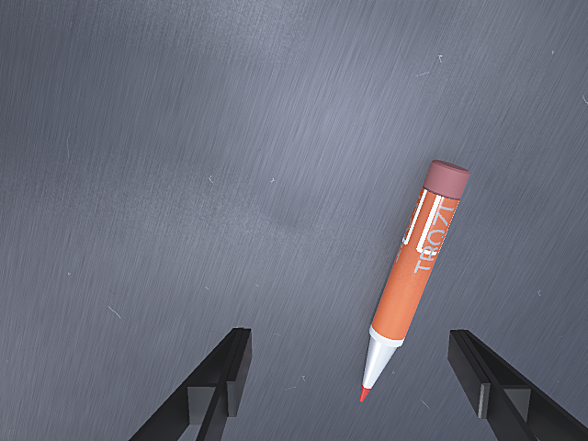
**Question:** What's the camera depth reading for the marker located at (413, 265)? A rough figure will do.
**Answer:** It's about 22 cm away.

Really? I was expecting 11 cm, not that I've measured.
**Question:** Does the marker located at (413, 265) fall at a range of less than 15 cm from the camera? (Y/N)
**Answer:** N.

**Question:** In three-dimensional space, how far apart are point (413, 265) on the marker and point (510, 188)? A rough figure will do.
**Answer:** Around 6 cm, point to point.

